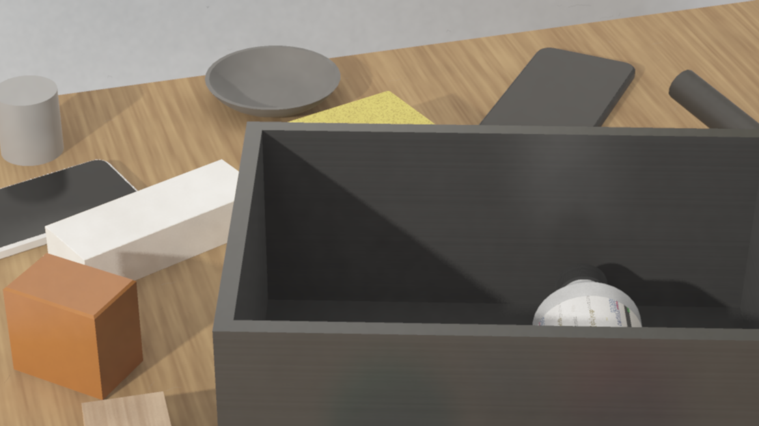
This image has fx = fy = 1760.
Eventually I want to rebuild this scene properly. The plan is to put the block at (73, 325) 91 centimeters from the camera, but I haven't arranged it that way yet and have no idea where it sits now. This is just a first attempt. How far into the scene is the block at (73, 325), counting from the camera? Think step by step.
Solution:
True size ~ 8.0 cm
Edge pixels: (5, 304), (141, 347)
Size in pixels = sqrt((141 - 5)**2 + (347 - 304)**2) = 143 px
Depth = focal length * true size / size in pixels = 1760 * 8.0 / 143 = 98.5 cm
